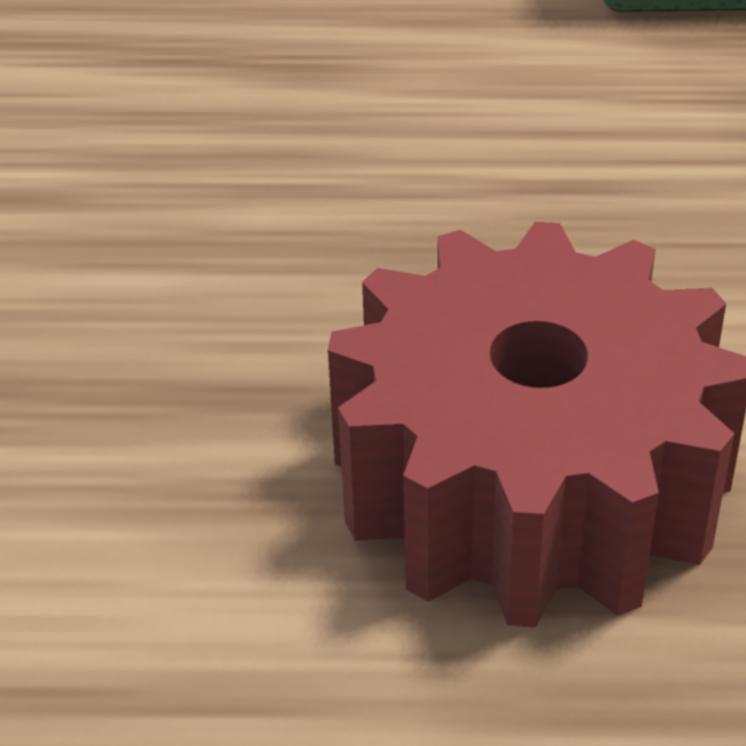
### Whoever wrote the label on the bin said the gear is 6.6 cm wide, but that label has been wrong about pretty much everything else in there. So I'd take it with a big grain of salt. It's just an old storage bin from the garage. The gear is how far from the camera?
About 19.5 cm

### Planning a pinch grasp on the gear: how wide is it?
About 5.3 cm

